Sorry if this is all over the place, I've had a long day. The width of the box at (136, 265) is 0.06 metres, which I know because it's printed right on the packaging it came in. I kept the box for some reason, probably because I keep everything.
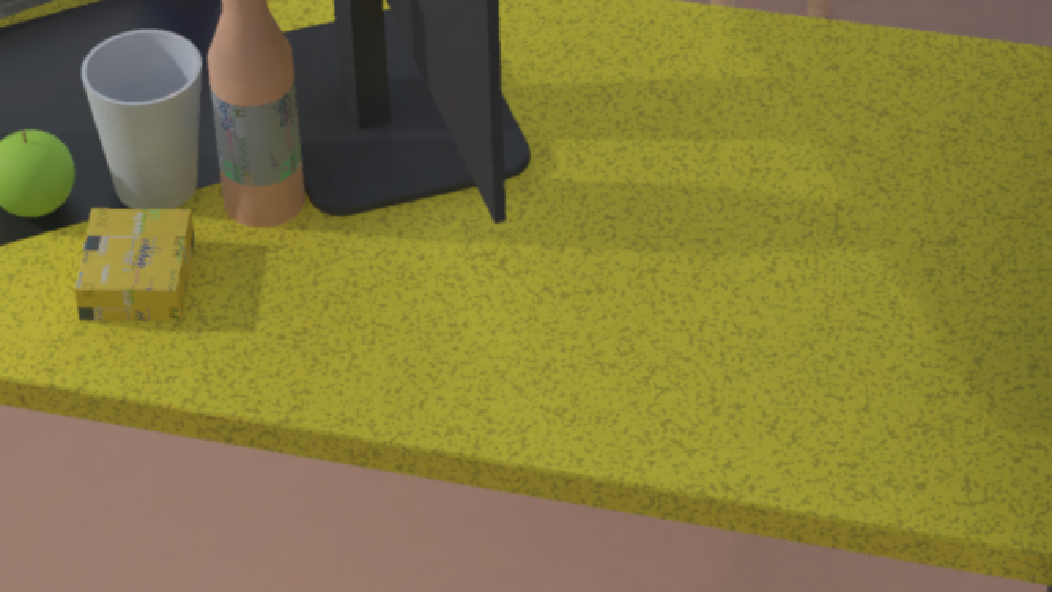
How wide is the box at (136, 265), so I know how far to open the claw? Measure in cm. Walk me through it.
True size = 6.0 cm (given)
So the width is 6.0 cm.
